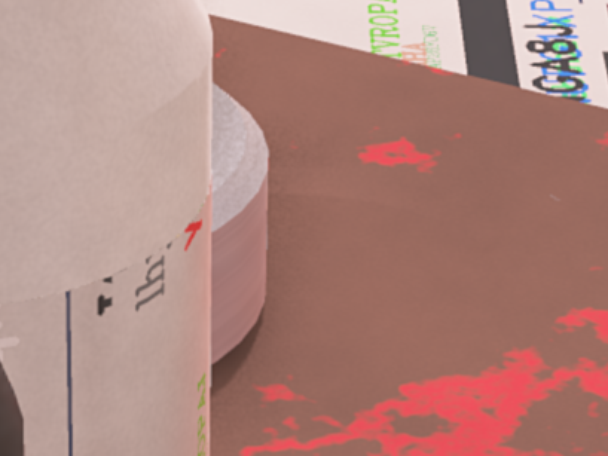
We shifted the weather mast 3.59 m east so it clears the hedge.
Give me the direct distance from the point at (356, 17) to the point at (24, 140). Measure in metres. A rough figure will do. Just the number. 0.35
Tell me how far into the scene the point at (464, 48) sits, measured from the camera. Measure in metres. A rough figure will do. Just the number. 0.72
